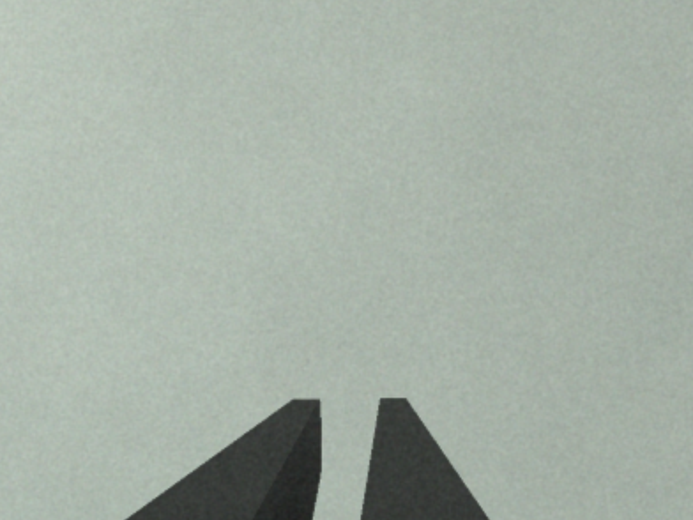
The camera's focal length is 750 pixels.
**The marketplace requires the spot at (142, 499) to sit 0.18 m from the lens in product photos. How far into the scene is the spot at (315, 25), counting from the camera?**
around 0.261 m

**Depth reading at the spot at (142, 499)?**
around 0.294 m

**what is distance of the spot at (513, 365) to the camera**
around 0.27 m

